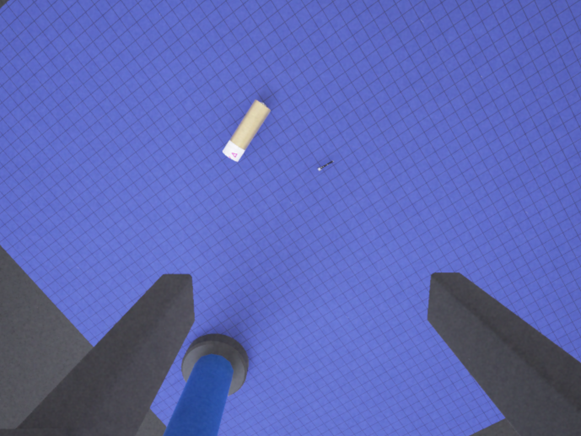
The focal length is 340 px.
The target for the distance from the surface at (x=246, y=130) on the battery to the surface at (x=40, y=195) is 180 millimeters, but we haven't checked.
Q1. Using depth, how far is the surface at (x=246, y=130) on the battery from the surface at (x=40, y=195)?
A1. 277 millimeters.

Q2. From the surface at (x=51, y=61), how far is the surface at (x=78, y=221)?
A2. 189 millimeters.

